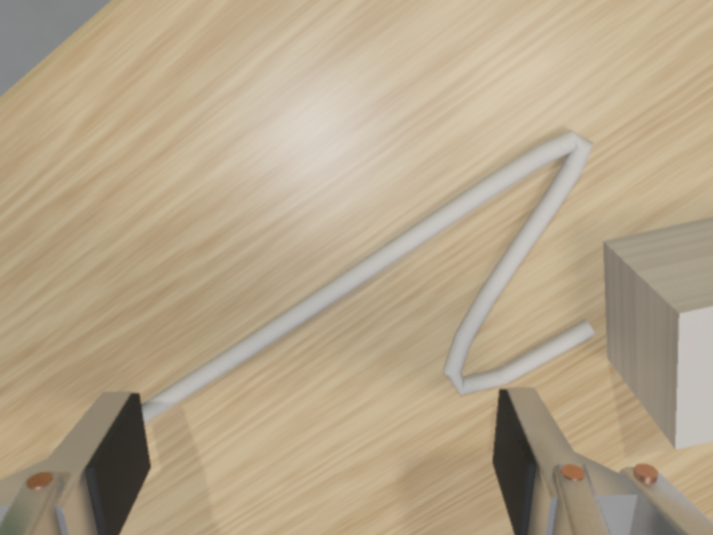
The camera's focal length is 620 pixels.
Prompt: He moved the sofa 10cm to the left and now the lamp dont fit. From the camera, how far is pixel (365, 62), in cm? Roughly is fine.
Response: Estimated at 15cm.

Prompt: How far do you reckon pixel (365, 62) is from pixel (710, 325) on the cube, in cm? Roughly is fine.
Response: approx 10cm

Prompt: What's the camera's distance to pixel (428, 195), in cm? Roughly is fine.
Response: I'd say 16cm.

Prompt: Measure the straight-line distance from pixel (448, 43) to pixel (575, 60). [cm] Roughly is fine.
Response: Close to 3cm.

